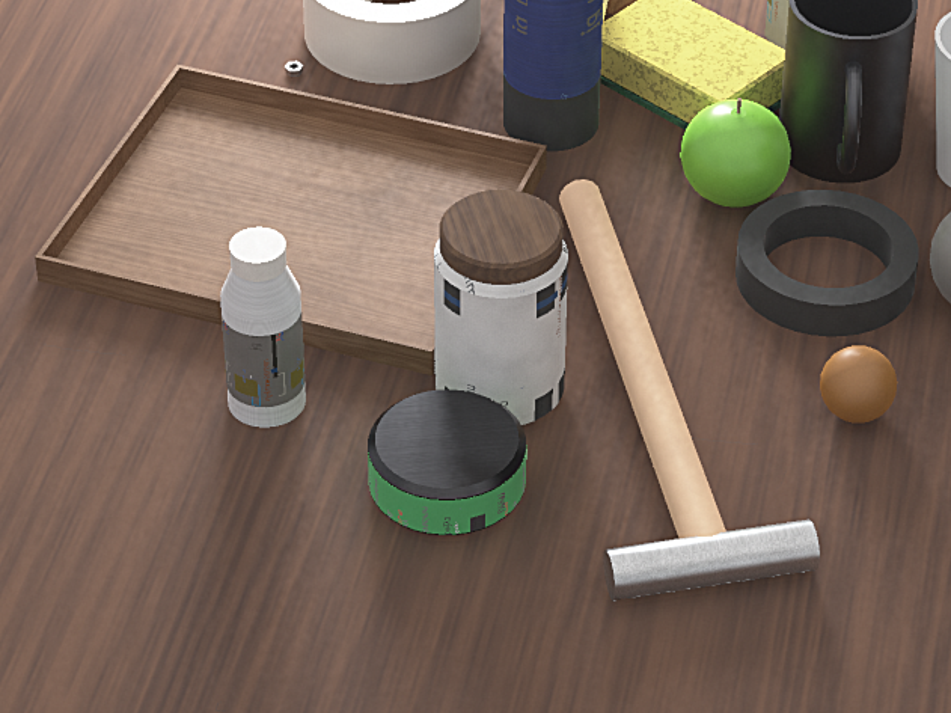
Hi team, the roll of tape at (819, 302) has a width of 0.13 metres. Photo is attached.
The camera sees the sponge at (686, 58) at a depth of 2.31 metres.
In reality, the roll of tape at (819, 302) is 0.13 metres wide.
